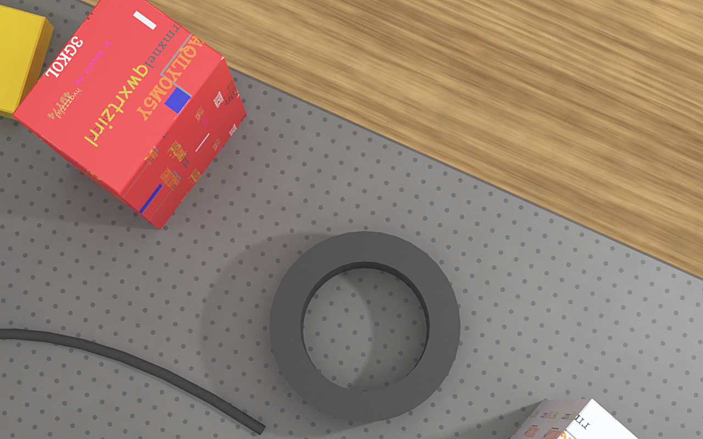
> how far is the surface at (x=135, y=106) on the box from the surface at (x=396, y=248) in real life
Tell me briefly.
Roughly 0.194 meters.
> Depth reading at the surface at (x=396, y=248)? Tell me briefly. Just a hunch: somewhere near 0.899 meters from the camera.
About 0.949 meters.
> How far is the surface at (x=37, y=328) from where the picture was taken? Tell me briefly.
The camera is 0.993 meters from the surface at (x=37, y=328).
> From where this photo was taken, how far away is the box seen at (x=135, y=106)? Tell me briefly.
I'd say 0.836 meters.
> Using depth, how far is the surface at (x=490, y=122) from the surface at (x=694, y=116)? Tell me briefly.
Around 0.225 meters, point to point.
